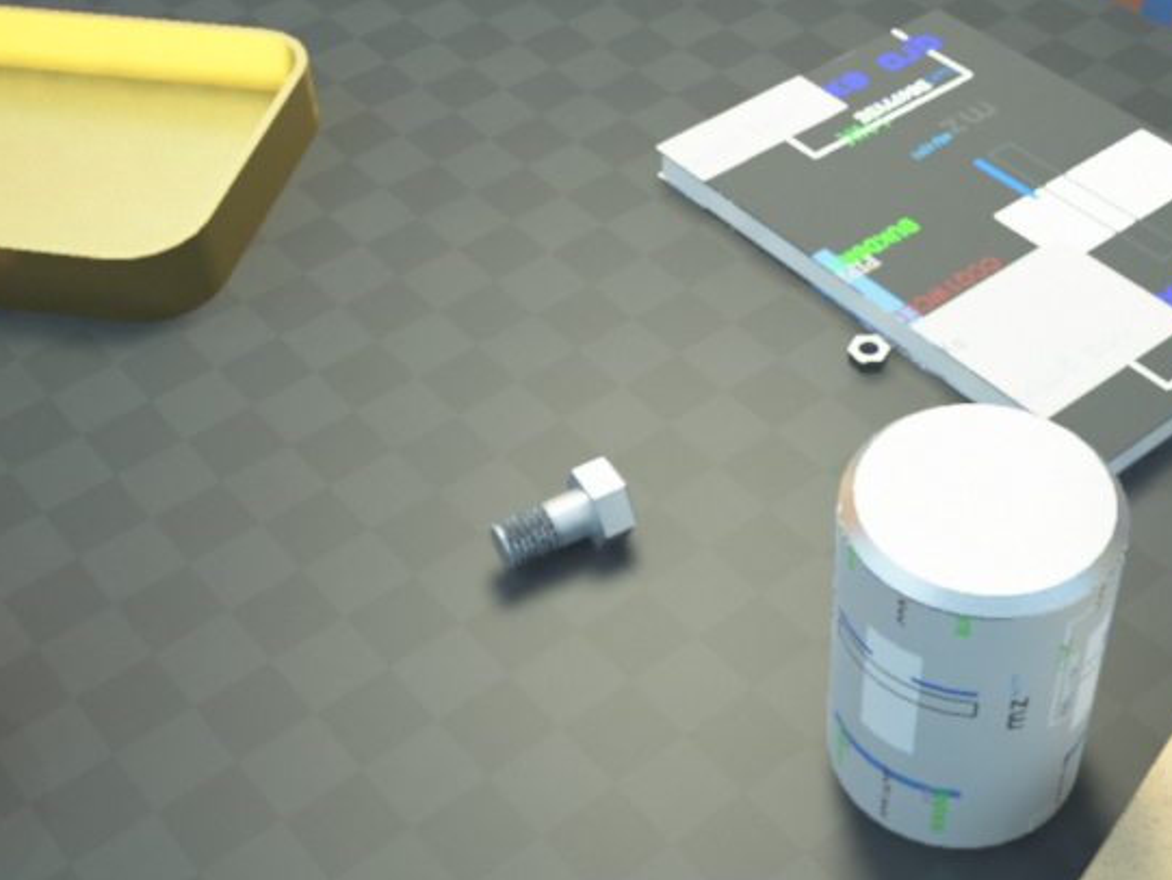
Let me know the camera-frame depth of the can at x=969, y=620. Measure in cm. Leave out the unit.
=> 42
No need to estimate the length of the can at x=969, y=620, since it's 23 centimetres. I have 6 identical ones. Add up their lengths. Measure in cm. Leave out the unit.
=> 138
